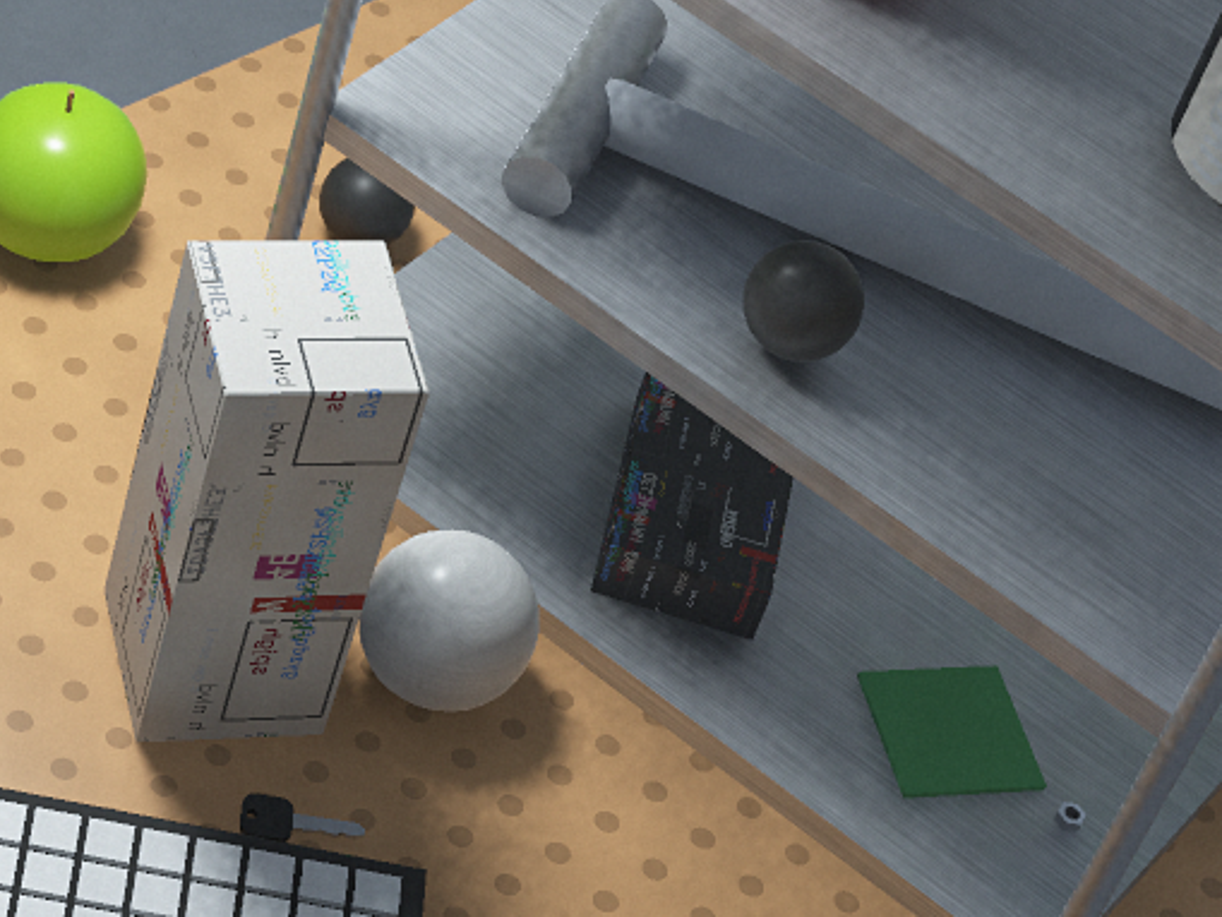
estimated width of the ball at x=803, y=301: 0.04 m
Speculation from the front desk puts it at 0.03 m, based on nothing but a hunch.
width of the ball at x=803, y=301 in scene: 0.04 m
